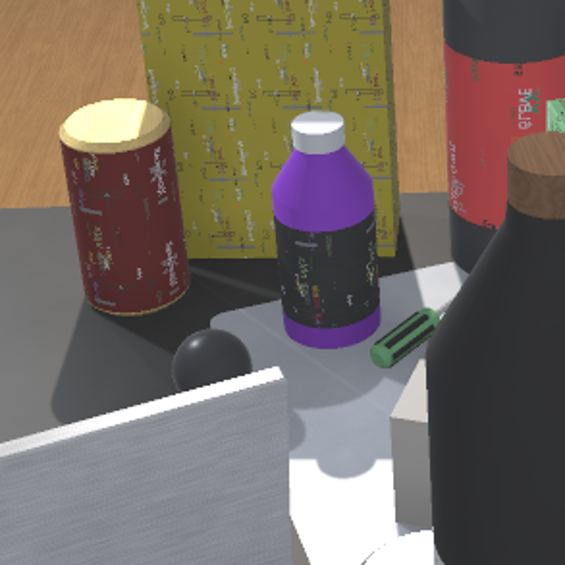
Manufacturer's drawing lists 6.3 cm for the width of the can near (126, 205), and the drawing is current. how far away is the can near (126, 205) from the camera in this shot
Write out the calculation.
Actual size: about 6.3 cm (given)
Opposite edges: (73, 214), (180, 201)
Apparent size = sqrt((180 - 73)^2 + (214 - 201)^2) = 108 px
Focal length: about 1590 px
Depth = focal length * actual size / apparent size = 1590 * 6.3 / 108 = 92.8 cm
